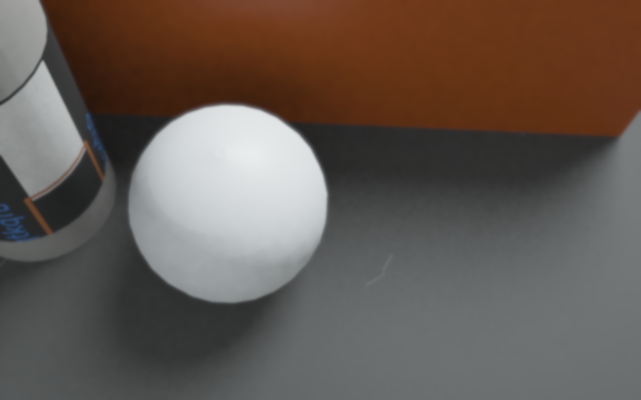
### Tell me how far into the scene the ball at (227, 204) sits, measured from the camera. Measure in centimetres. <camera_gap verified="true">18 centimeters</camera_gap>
18 centimeters

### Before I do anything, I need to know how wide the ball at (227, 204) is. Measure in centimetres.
Roughly 5.5 centimeters

